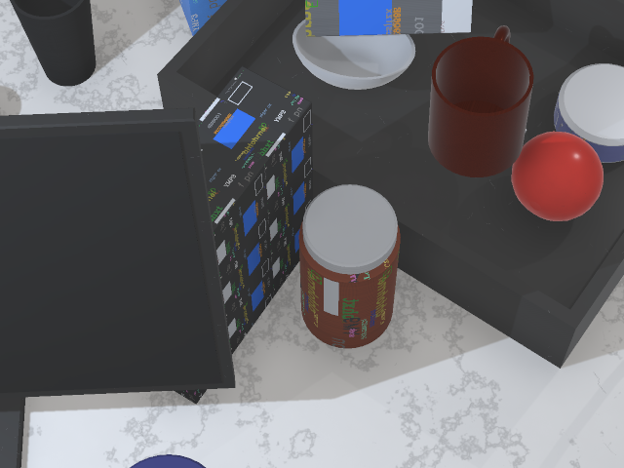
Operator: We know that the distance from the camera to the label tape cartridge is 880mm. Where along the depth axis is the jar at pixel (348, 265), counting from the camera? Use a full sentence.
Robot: In camera coordinates, the jar at pixel (348, 265) has a depth of 943mm.
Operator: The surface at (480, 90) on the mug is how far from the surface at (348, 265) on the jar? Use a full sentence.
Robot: The Euclidean distance from the surface at (348, 265) on the jar to the surface at (480, 90) on the mug measures 240mm.
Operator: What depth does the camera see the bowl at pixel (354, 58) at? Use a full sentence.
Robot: The distance from the camera to the bowl at pixel (354, 58) is 1154mm.
